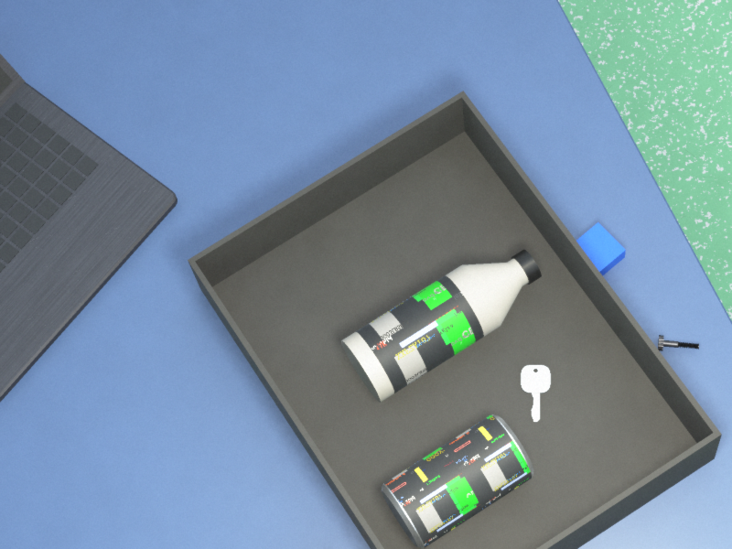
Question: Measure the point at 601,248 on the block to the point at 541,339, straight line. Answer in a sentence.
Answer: A straight line from the point at 601,248 on the block to the point at 541,339 would be 0.1 meters long.

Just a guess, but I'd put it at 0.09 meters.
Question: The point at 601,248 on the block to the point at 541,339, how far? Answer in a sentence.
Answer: The point at 601,248 on the block and the point at 541,339 are 0.1 meters apart.

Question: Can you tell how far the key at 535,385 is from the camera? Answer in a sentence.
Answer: Measured from the camera, the key at 535,385 is 1.76 meters away.

